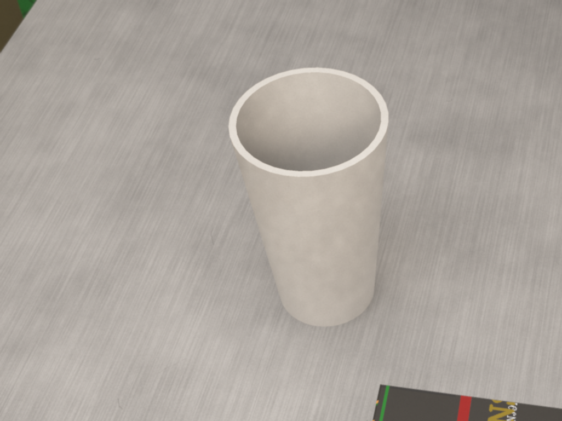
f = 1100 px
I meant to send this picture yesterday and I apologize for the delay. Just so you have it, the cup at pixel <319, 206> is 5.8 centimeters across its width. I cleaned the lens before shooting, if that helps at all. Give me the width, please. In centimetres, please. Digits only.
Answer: 5.8
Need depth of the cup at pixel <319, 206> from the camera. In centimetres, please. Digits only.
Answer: 44.7
